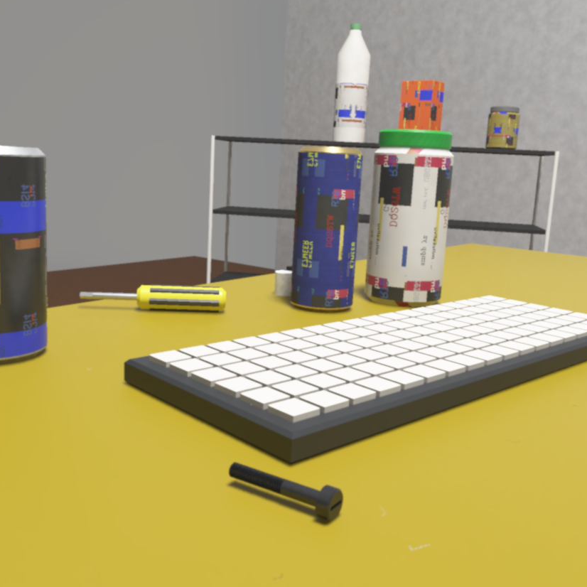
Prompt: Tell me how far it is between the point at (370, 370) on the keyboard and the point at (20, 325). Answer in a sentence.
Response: The Euclidean distance from the point at (370, 370) on the keyboard to the point at (20, 325) measures 19.9 centimetres.

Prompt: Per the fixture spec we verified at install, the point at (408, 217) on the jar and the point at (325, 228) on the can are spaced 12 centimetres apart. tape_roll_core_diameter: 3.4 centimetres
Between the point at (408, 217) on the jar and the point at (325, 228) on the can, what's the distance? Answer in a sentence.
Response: In the real scene, the point at (408, 217) on the jar and the point at (325, 228) on the can are separated by 12 centimetres, point to point.

